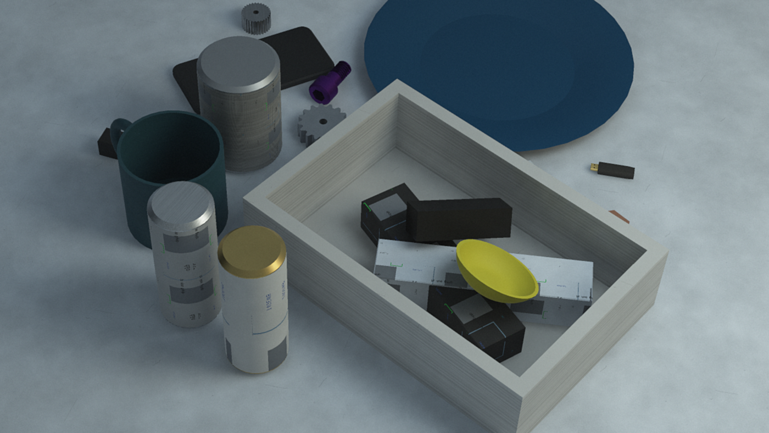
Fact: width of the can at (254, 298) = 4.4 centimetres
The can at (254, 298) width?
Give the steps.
Actual size ≈ 4.4 cm (your figure)
Answer: 4.4 cm
